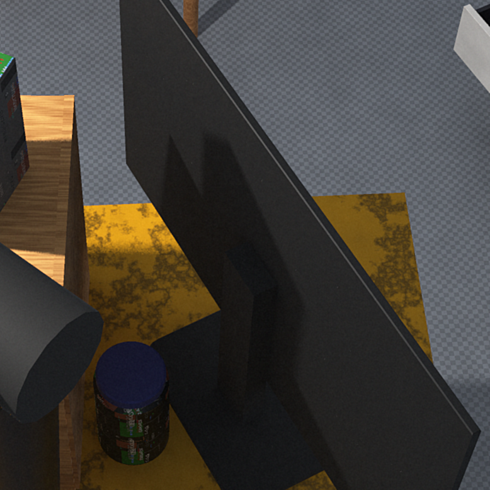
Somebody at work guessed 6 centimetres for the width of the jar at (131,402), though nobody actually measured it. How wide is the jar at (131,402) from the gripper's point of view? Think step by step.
Depth ≈ 151.4 cm
Edge pixels: (95, 403), (169, 403)
Size in pixels = 169 - 95 = 74 px
Focal length ≈ 1500 px
Physical size = depth × size in pixels / focal length = 151.4 × 74 / 1500 = 7.5 cm
